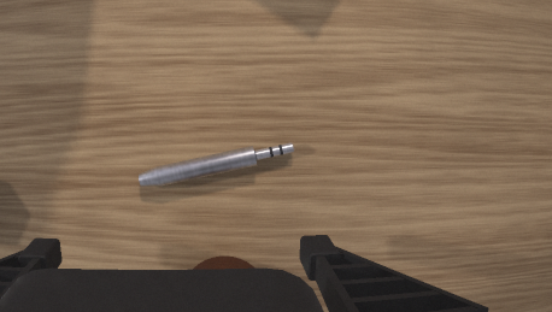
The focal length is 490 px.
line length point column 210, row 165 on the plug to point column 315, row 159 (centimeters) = 3.9
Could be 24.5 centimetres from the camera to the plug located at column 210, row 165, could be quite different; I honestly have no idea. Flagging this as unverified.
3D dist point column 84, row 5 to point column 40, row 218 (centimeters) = 8.2
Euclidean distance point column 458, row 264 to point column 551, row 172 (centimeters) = 5.7
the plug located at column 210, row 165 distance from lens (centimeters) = 16.6
